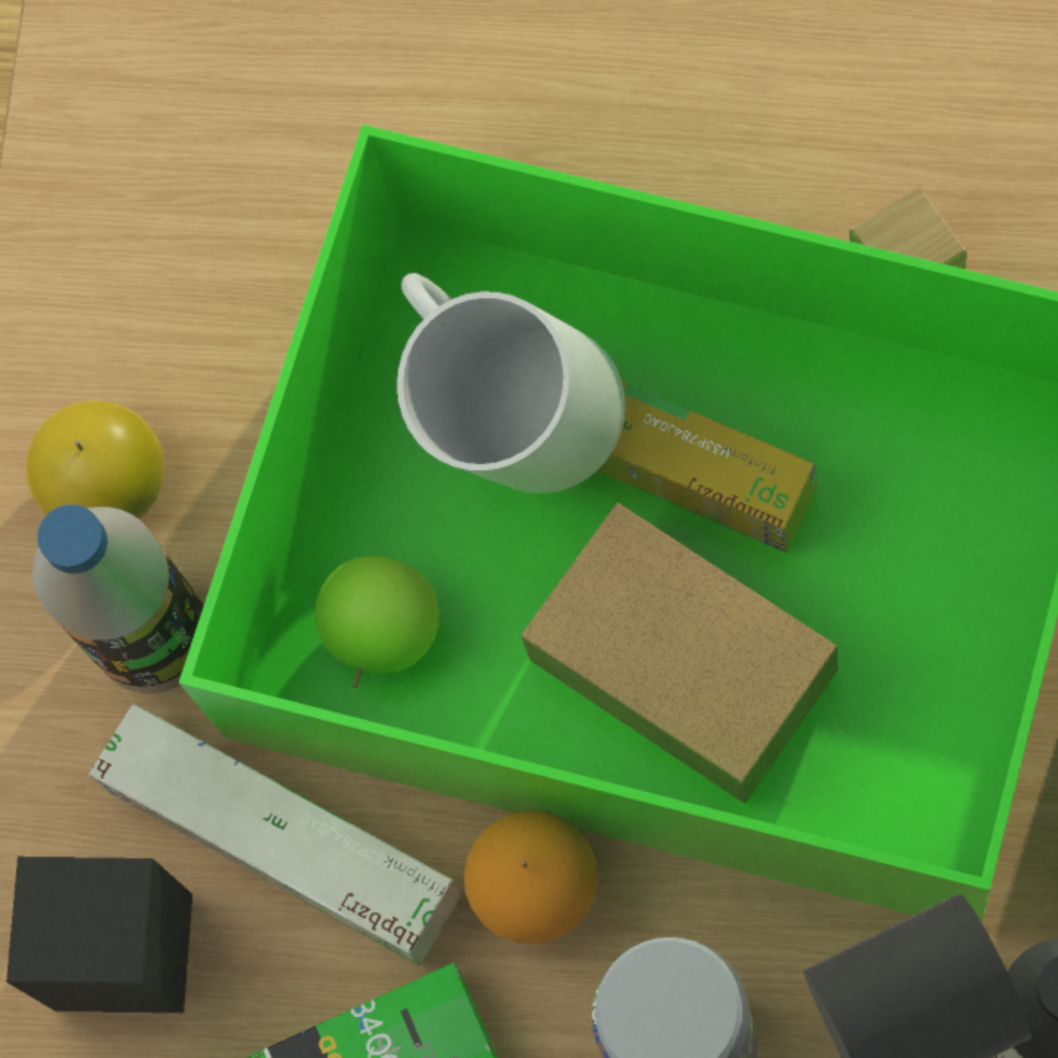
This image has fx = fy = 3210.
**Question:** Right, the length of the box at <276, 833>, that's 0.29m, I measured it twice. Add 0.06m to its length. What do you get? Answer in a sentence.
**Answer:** That comes to 0.35m.

